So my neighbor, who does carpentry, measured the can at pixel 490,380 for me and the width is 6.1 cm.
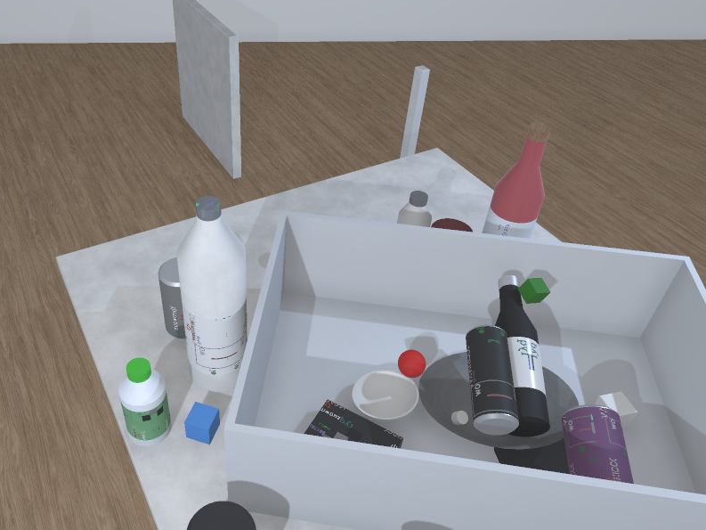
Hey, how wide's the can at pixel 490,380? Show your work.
True size = 6.1 cm (given)
There's nothing to calculate: the width is 6.1 cm.
